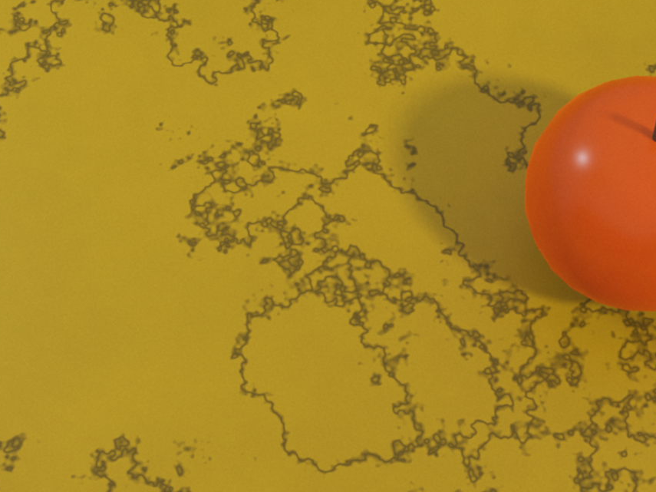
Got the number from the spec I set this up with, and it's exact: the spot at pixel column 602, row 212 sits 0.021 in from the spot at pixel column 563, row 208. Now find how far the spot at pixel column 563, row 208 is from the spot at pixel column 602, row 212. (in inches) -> Roughly 0.5 in. The 0.021 in figure must have the wrong number or unit.
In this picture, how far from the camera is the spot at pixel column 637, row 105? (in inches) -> around 17.6 in
